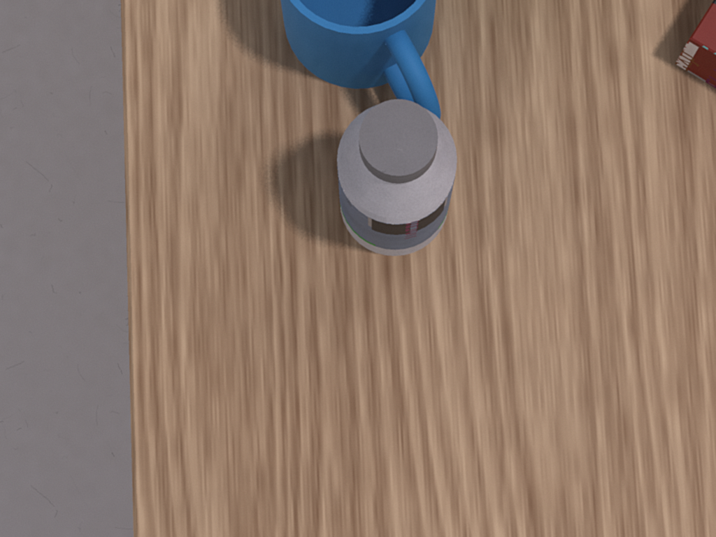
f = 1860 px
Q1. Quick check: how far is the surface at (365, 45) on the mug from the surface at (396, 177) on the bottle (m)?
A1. 0.085 m.

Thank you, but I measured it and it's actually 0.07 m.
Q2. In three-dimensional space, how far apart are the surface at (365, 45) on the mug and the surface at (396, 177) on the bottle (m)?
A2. 0.07 m.

